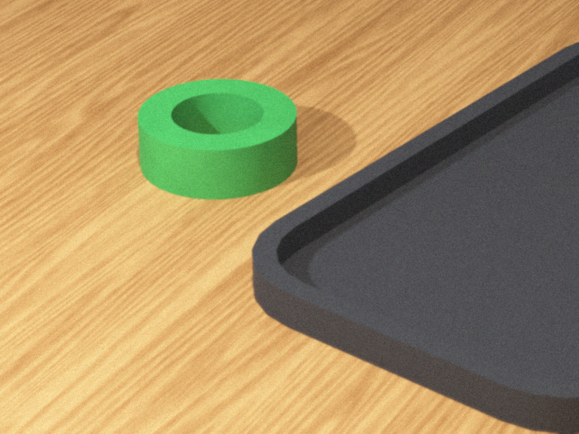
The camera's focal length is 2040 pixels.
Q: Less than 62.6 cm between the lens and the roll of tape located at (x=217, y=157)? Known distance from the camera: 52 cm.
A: Yes
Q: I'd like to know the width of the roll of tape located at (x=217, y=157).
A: About 4.1 cm
